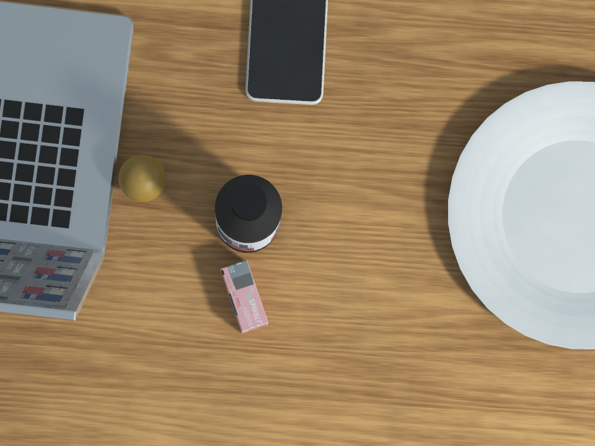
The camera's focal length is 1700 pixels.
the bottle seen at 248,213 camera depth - 1.43 m.
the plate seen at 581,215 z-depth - 1.57 m.
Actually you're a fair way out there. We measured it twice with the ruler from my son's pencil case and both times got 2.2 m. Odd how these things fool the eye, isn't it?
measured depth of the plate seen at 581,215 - 2.2 m.
